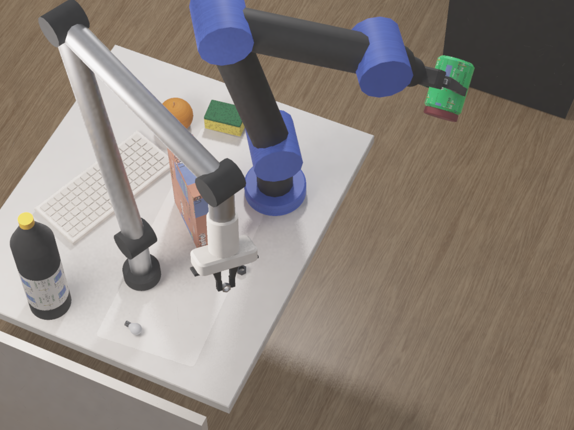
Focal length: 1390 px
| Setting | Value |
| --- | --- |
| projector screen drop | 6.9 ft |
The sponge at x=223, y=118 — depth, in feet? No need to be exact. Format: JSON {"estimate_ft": 10}
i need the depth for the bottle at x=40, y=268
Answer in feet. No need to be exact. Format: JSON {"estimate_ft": 9}
